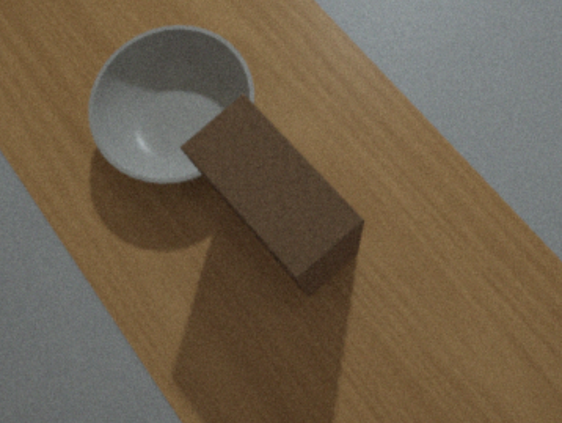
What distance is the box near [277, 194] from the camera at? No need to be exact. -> around 0.24 m
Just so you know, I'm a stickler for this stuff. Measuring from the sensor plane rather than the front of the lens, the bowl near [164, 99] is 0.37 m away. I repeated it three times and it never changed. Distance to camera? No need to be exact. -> 0.37 m
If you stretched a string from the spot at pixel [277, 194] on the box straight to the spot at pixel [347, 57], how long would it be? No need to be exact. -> around 0.17 m
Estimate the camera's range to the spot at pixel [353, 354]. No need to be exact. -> around 0.31 m
